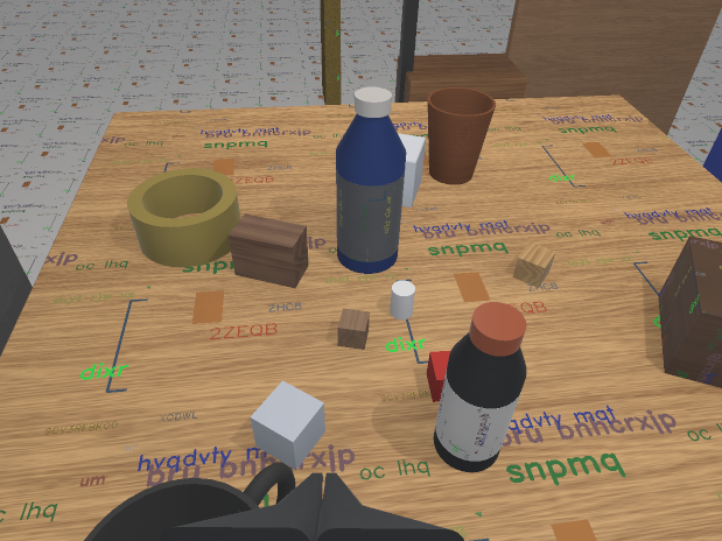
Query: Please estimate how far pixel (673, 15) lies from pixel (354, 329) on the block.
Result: 2062mm
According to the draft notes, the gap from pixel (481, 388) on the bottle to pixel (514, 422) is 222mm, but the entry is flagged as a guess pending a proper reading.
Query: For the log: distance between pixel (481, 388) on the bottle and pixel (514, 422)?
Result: 108mm
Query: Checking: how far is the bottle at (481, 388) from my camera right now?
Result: 313mm
